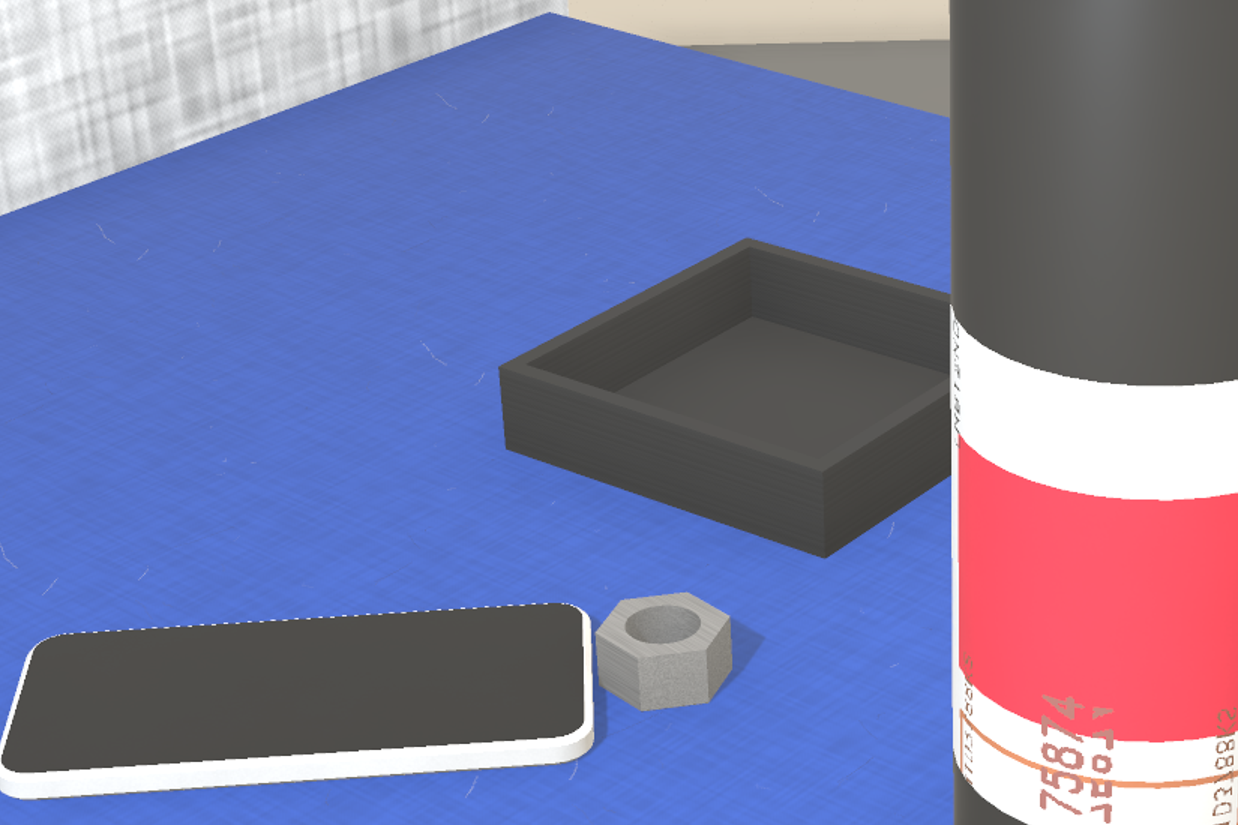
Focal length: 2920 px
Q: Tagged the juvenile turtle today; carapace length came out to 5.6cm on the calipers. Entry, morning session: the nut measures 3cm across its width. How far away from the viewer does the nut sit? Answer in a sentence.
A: The depth of the nut is 65.8cm.
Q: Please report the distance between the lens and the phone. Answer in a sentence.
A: The distance between the lens and the phone is 65.5cm.
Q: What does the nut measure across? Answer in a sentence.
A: Measured across, the nut comes to 3cm.
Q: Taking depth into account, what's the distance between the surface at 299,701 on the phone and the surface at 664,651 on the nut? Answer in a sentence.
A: The 3D distance between the surface at 299,701 on the phone and the surface at 664,651 on the nut comes to 8.2cm.
